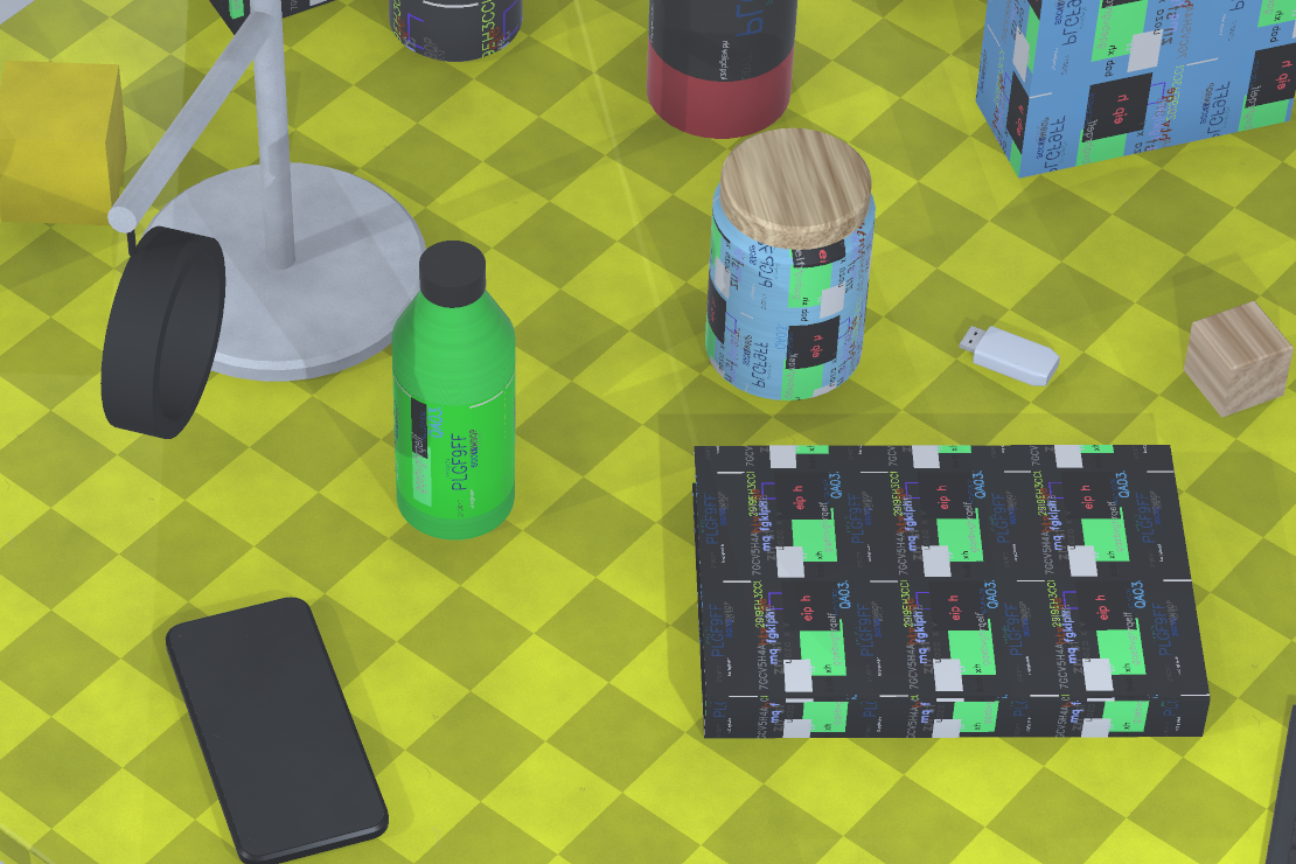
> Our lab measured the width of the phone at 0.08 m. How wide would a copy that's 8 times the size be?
0.64 m
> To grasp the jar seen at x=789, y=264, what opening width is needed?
0.09 m
